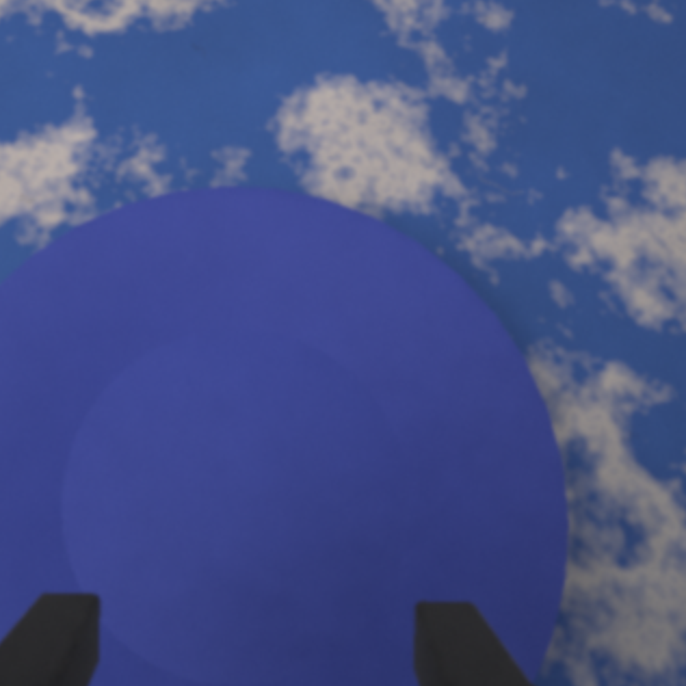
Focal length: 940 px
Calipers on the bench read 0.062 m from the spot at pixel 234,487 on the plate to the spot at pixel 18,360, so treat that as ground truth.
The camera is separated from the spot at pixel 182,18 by 0.282 m.
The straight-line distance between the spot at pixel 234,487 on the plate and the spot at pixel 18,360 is 0.062 m.
